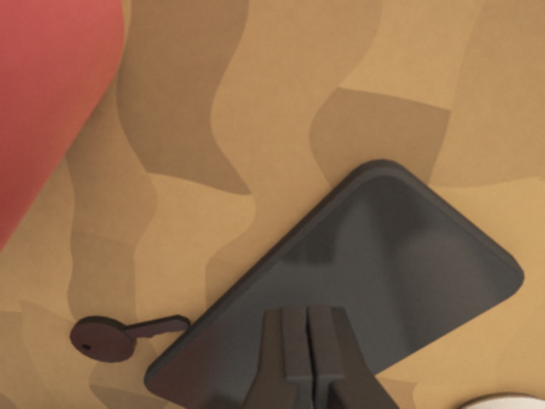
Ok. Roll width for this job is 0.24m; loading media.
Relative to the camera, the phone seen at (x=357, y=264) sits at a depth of 0.124m.
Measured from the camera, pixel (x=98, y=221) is 0.131m away.
